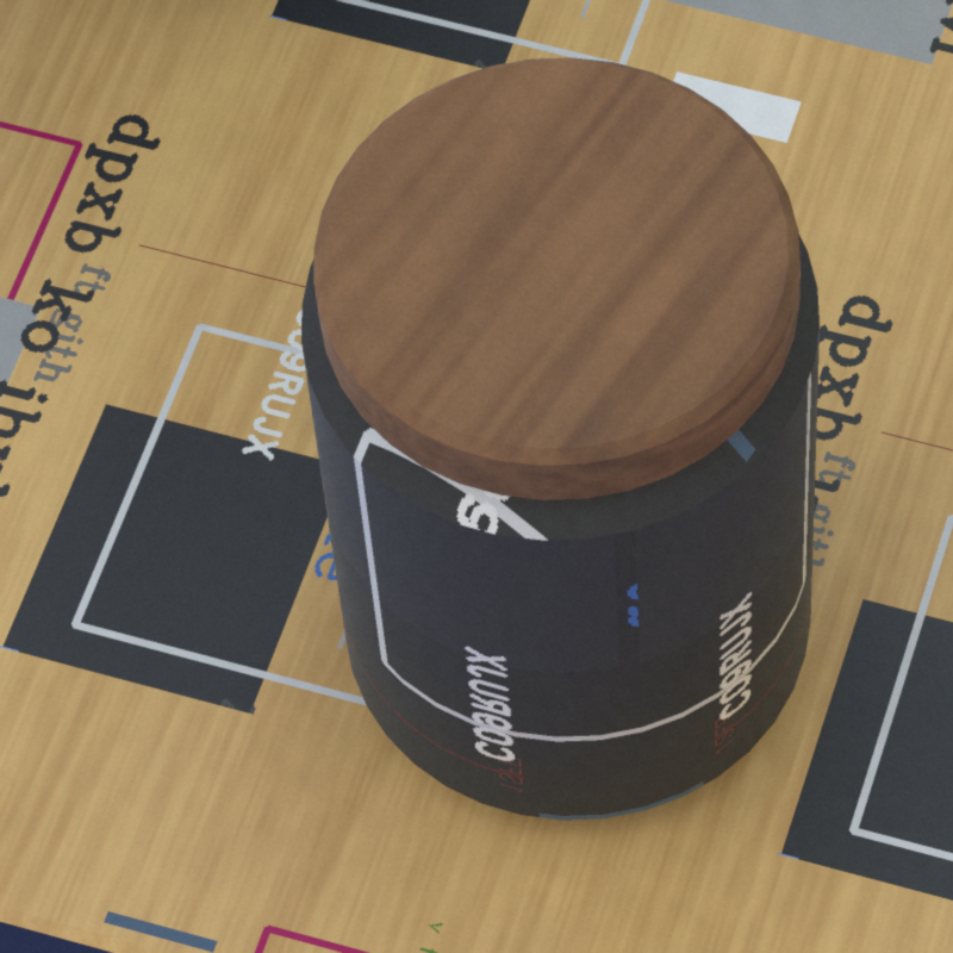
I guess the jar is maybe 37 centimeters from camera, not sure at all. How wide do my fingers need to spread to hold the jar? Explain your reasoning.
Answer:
Distance from the camera ≈ 78.4 cm
Edges: (316, 438), (815, 438)
Size in the image = 815 − 316 = 499 px
Focal length ≈ 4660 px
Physical size = distance from the camera × size in the image / focal length = 78.4 × 499 / 4660 = 8.4 cm
